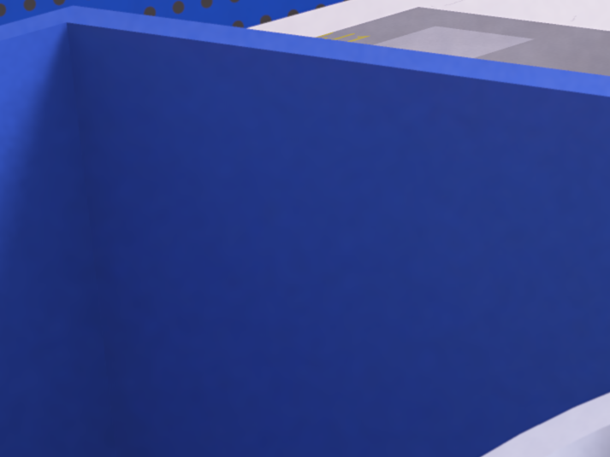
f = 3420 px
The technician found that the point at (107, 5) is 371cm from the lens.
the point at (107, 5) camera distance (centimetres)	371
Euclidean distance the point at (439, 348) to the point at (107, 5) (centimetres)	317.4
